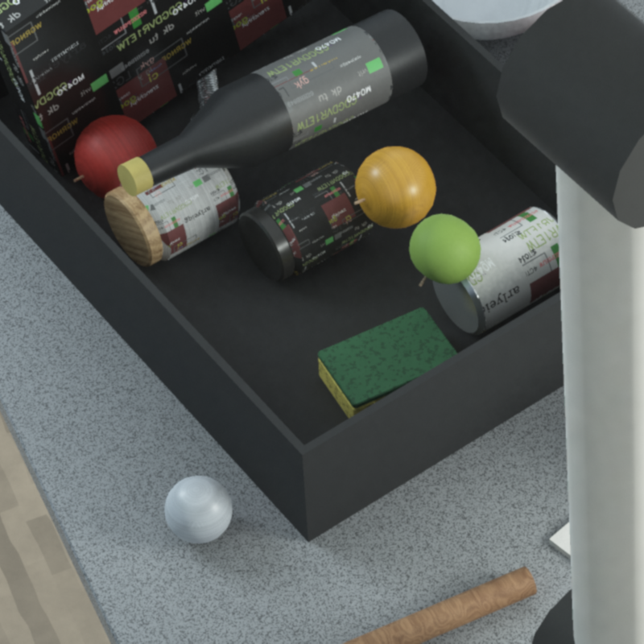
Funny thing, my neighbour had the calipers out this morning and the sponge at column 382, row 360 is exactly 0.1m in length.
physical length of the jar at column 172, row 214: 0.1m
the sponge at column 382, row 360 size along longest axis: 0.1m
